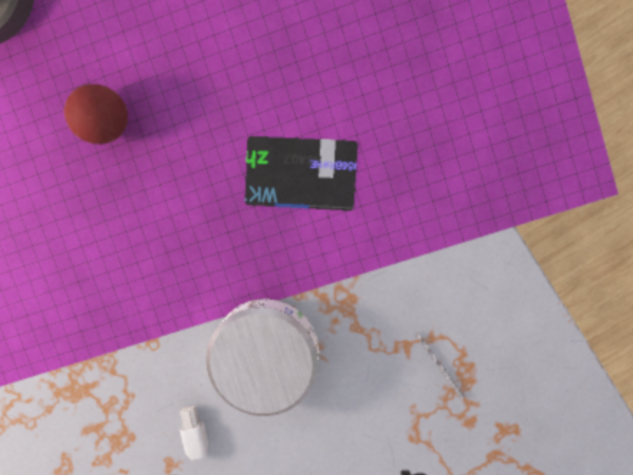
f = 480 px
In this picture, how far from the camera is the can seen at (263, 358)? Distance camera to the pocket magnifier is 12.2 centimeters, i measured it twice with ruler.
35.7 centimeters

